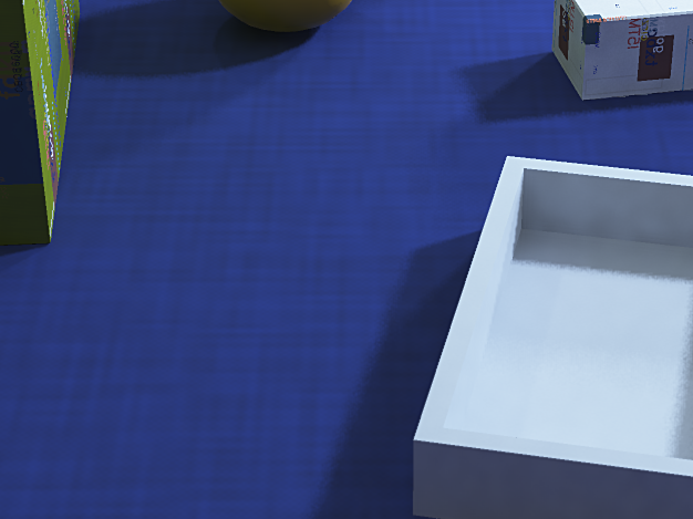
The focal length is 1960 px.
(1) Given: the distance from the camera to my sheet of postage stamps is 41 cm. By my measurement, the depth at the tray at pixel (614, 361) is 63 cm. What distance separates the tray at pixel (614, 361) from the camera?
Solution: 63 cm.
